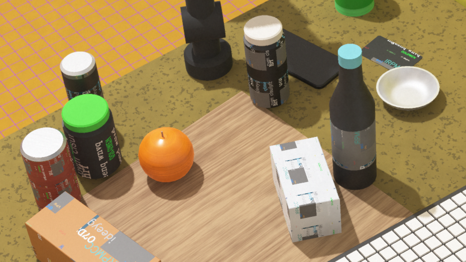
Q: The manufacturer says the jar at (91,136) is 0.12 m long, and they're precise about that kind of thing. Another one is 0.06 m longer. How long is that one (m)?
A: 0.18
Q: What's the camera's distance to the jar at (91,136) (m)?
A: 1.58
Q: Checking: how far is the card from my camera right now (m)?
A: 1.74
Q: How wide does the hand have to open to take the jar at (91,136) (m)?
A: 0.07
